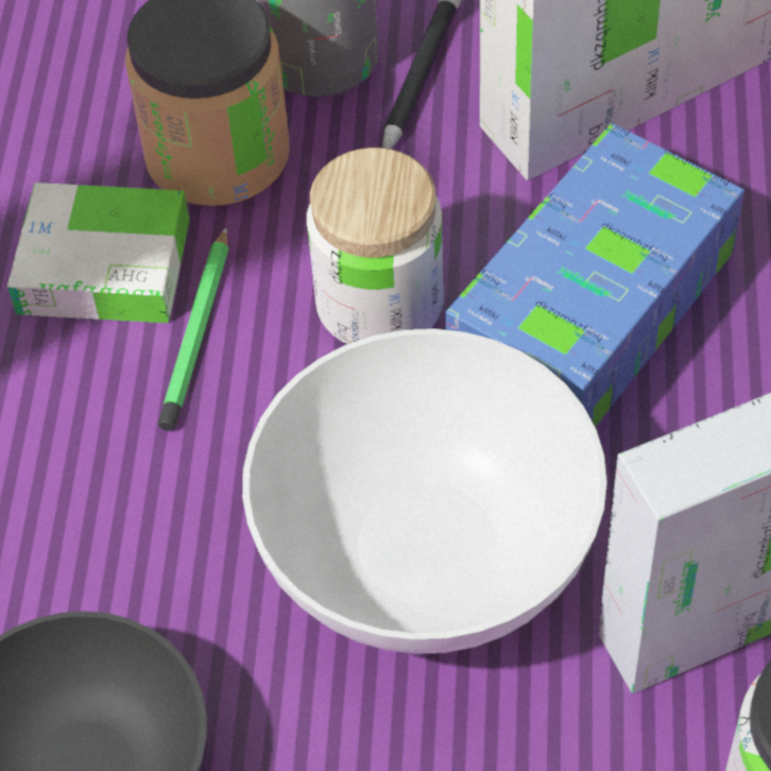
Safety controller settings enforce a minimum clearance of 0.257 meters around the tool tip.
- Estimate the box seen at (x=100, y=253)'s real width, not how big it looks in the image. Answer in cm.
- My estimate is 9.3 centimeters.
